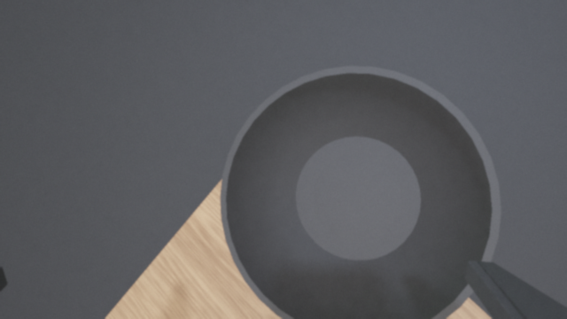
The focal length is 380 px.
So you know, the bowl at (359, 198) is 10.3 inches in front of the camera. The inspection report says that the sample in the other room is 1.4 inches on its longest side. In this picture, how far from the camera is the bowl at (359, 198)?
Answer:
I'll go with the given 10.3 inches.
